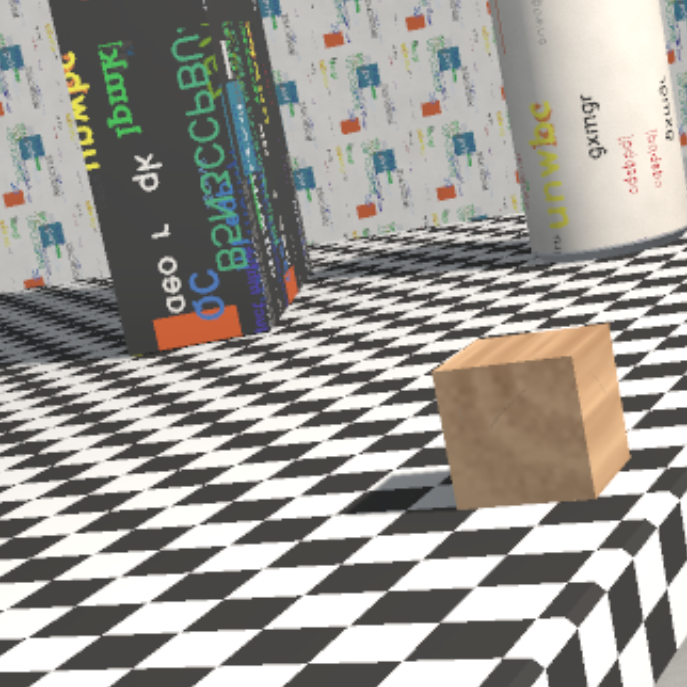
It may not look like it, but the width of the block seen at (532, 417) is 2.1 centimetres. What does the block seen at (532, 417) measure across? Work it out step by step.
Real size = 2.1 cm, as given
There's nothing to calculate: the width is 2.1 cm.
